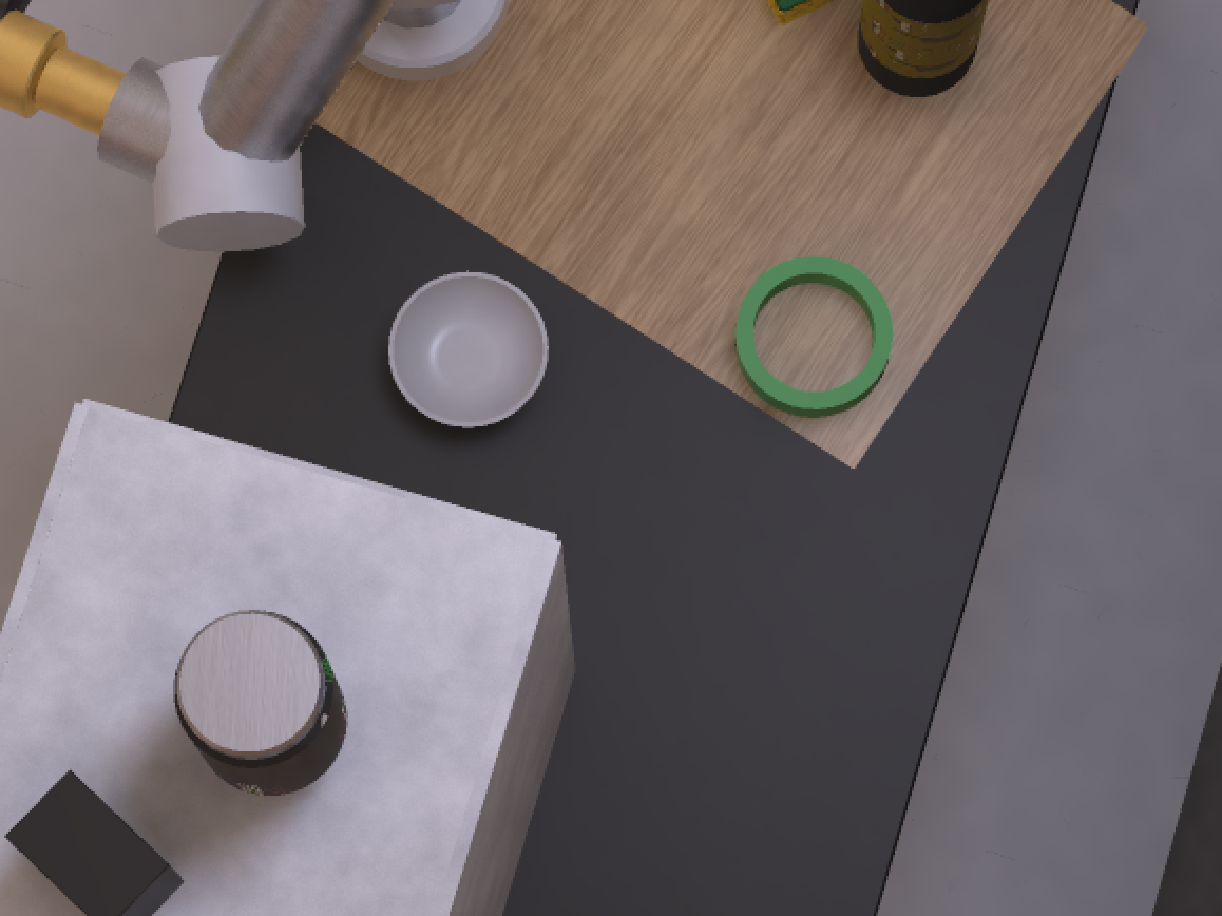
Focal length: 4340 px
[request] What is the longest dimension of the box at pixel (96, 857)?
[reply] 8 cm
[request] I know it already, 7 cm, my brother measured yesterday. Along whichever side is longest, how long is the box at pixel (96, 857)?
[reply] 7 cm
